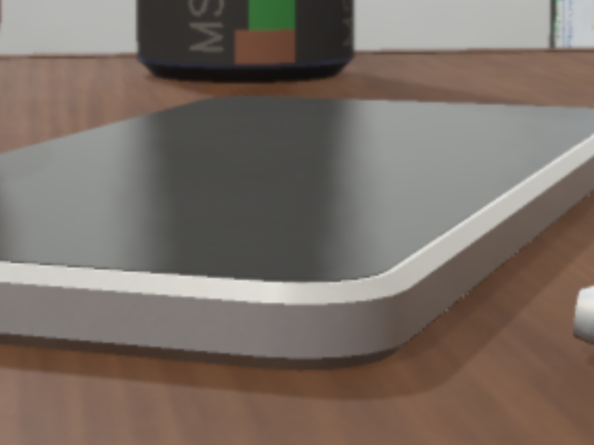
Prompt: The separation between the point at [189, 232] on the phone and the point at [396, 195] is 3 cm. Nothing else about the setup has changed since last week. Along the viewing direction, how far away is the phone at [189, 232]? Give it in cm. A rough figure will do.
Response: It's 17 cm away.

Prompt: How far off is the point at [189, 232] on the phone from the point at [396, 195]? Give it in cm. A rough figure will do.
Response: It's 3 cm.

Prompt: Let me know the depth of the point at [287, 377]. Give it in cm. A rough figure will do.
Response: Depth: 15 cm.

